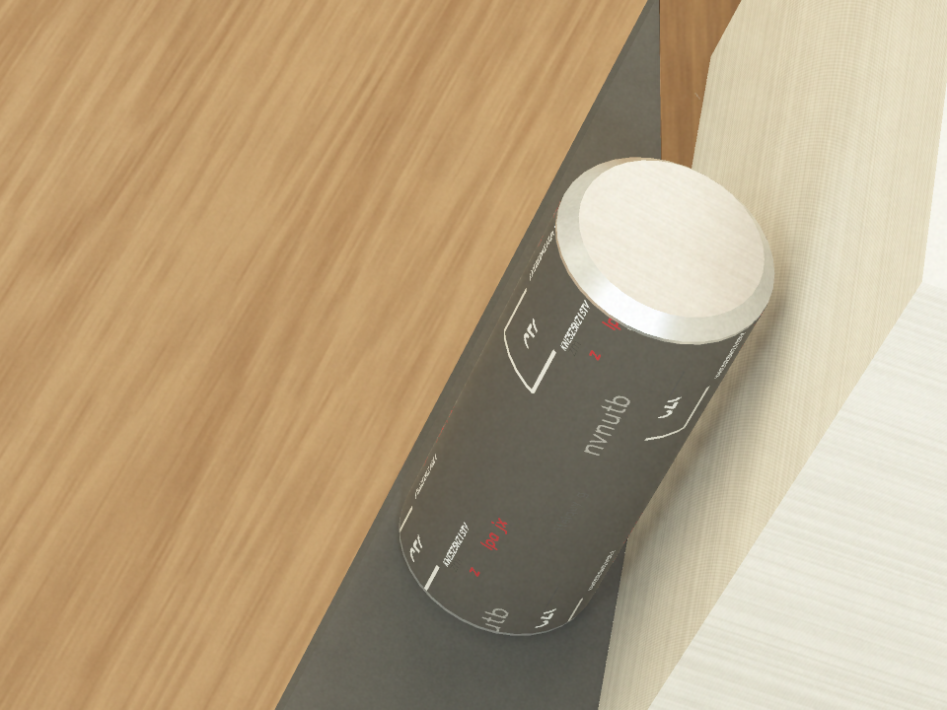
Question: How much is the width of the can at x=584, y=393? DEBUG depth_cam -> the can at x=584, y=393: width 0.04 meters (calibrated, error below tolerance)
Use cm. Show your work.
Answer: Real size ≈ 4.0 cm (your figure)
No estimate is needed, so the answer is 4.0 cm.
